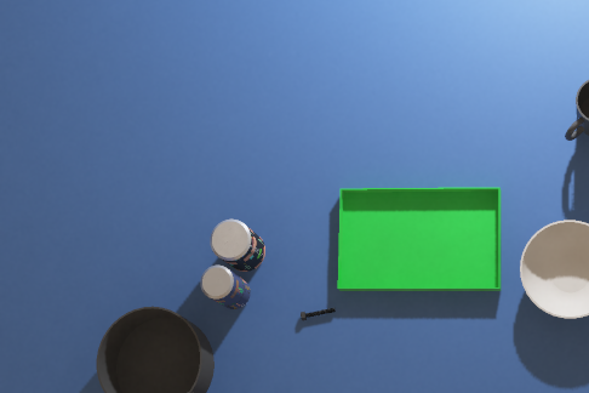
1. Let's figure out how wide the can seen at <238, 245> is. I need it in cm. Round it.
6 cm.
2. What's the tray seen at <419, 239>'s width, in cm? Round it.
17 cm.
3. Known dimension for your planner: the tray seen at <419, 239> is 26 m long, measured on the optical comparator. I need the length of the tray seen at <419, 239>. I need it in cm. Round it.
I think there's been a mix-up: it looks like 26 cm, not 26 m.
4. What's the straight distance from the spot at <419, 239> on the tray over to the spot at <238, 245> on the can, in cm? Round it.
30 cm.
